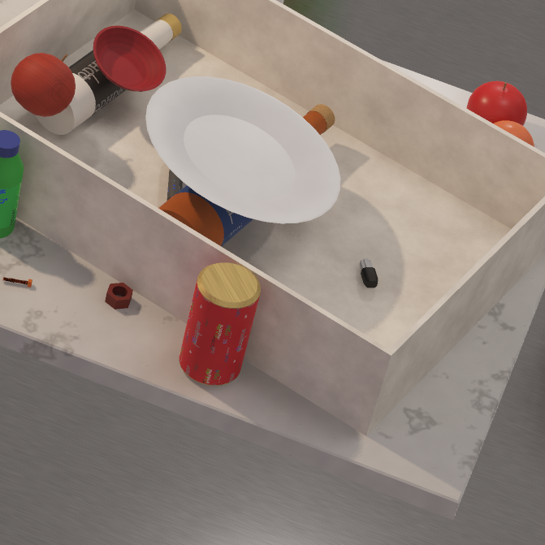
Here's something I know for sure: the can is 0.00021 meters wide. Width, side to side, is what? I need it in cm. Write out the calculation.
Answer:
0.00021 meters can't be right, so I'll go by the picture.
Distance ≈ 260.0 cm
Edges: (188, 316), (249, 331)
Size in pixels = √((249 − 188)² + (331 − 316)²) = 63 px
Focal length ≈ 2540 px
True size = distance × size in pixels / focal length = 260.0 × 63 / 2540 = 6.4 cm
